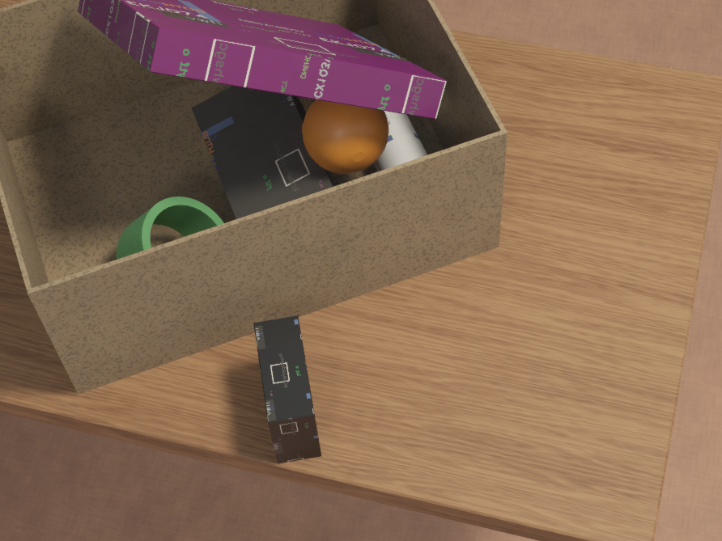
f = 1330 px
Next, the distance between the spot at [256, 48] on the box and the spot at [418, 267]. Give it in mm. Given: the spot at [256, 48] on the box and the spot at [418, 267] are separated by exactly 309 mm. 309 mm.
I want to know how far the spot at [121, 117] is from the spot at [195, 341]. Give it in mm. Approximately 307 mm.
